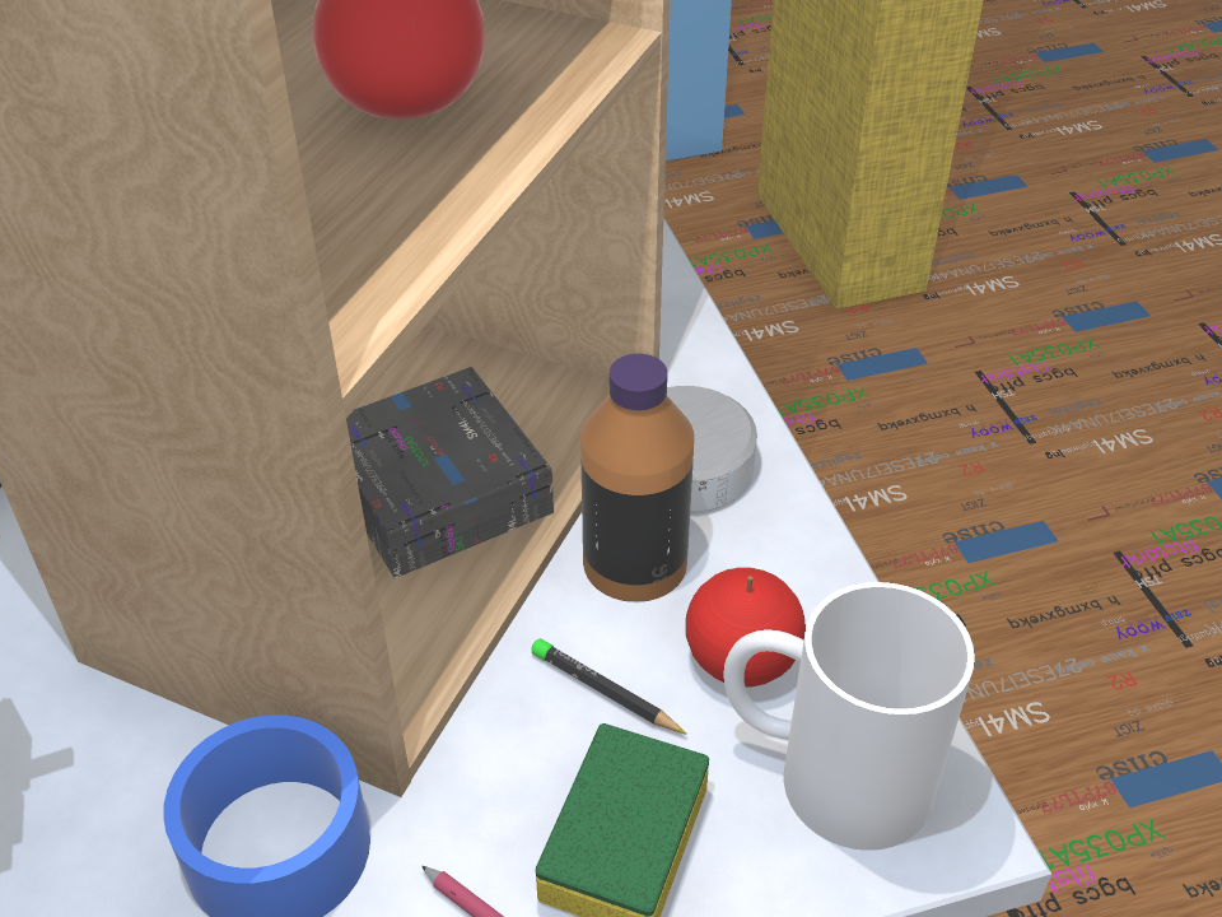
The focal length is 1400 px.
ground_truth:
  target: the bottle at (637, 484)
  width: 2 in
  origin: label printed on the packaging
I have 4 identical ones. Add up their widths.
Going by the figure you gave, it's 8 in.
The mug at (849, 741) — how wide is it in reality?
The physical width of the mug at (849, 741) comes out to 4 in.
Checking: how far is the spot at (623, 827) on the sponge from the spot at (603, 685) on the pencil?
The 3D distance between the spot at (623, 827) on the sponge and the spot at (603, 685) on the pencil comes to 3 in.
